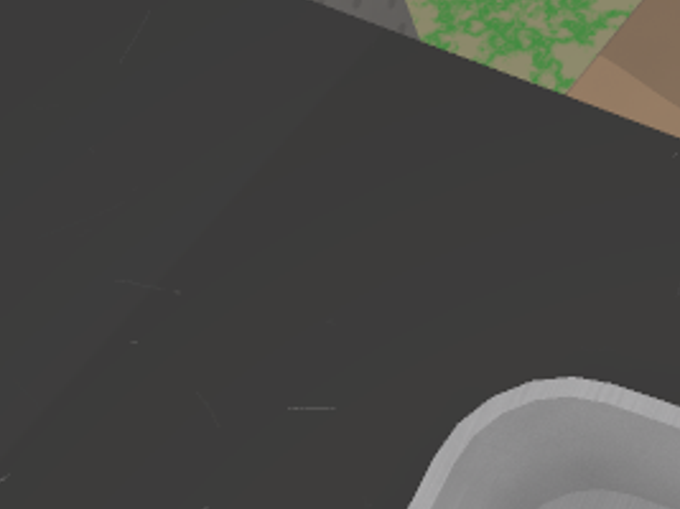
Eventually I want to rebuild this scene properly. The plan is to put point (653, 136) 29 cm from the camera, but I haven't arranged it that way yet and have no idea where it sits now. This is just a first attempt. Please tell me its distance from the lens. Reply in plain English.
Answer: I'd say 38.1 cm.
